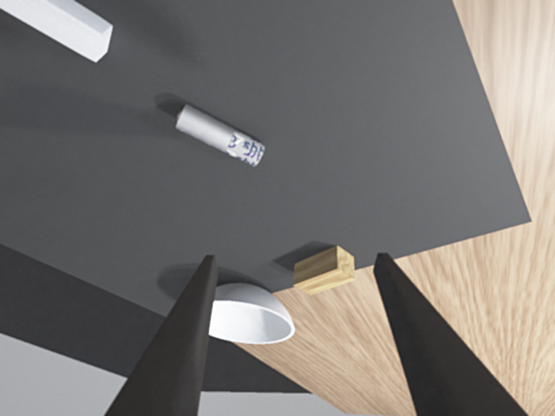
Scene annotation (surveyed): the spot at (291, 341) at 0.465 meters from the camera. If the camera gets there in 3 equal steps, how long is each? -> 0.155 meters
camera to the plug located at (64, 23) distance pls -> approximately 0.138 meters
